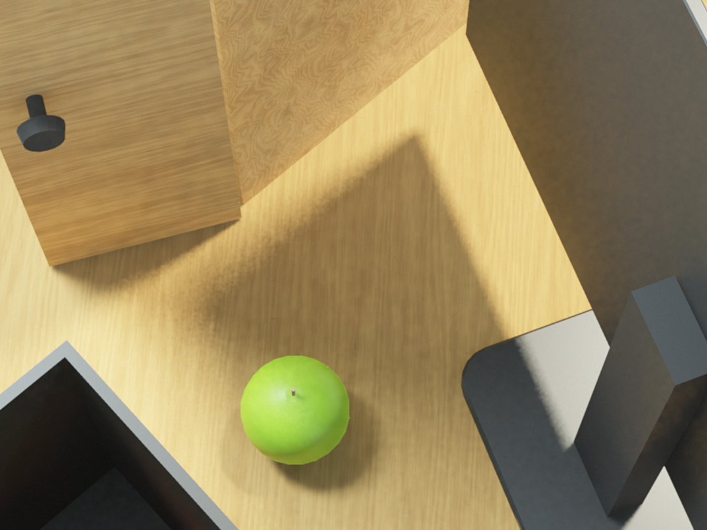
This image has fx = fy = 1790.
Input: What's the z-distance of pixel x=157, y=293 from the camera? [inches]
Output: The camera is separated from pixel x=157, y=293 by 48.5 inches.
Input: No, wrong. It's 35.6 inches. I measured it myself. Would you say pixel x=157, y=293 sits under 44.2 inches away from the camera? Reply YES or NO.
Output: YES
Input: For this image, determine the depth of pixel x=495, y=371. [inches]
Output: Pixel x=495, y=371 sits 34.7 inches from the camera.
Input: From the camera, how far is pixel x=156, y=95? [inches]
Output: The distance from the camera to pixel x=156, y=95 is 30.6 inches.
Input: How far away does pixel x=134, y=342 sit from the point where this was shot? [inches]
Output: The range from the camera to pixel x=134, y=342 is 35.2 inches.
